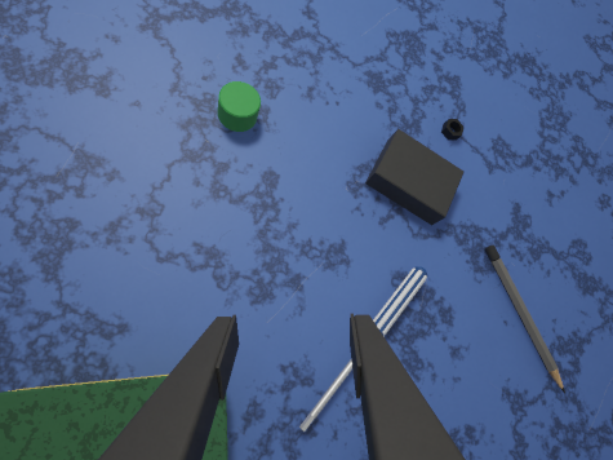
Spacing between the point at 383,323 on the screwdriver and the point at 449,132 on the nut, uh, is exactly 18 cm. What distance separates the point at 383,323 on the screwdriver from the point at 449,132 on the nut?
18 cm.

